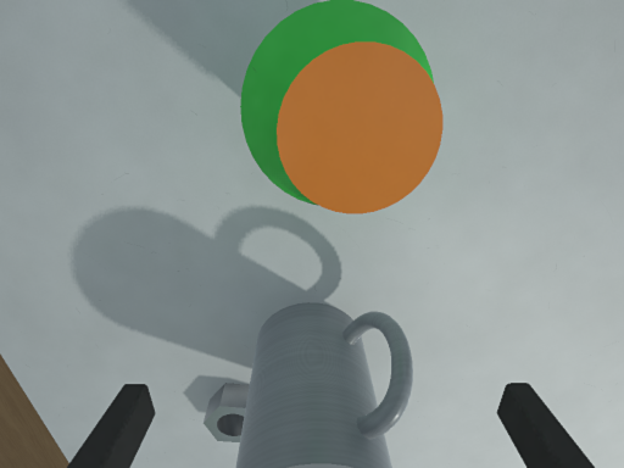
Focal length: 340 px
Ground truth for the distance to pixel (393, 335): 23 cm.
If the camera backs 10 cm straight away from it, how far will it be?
33 cm
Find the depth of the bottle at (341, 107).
approx. 8 cm
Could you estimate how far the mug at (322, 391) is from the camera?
approx. 22 cm
